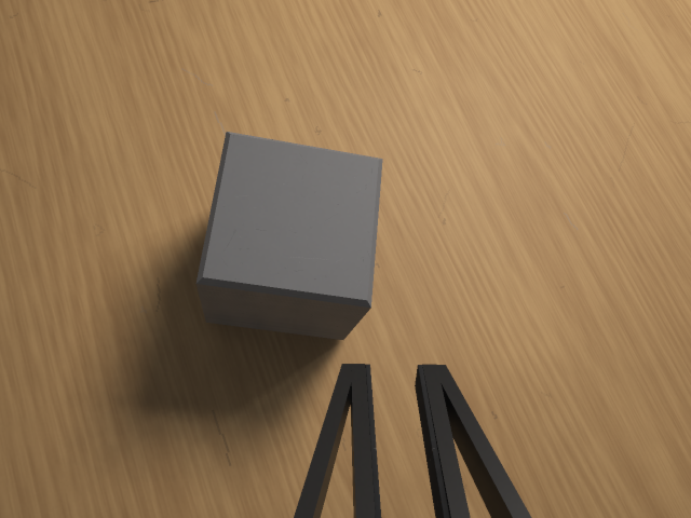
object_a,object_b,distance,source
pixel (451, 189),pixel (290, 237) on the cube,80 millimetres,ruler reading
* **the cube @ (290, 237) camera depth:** 130 millimetres.
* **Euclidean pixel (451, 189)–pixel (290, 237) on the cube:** 80 millimetres.
